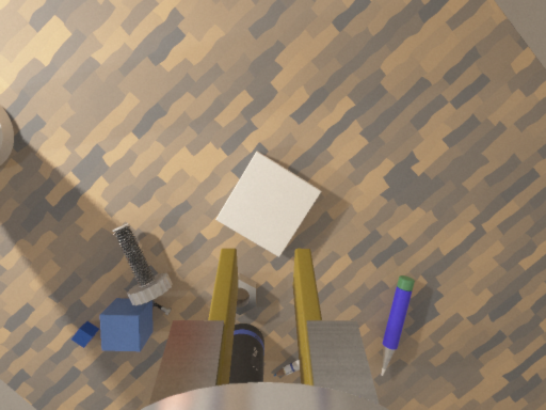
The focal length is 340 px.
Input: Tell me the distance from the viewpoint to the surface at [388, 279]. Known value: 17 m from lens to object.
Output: Roughly 16.6 in. The 17 m figure must have the wrong number or unit.
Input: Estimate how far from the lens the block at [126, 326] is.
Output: 15 in
